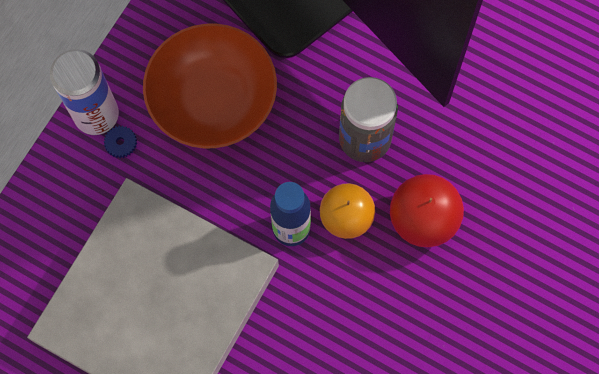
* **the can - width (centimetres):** 5
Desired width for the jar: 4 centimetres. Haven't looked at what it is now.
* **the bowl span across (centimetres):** 15
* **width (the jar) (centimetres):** 6
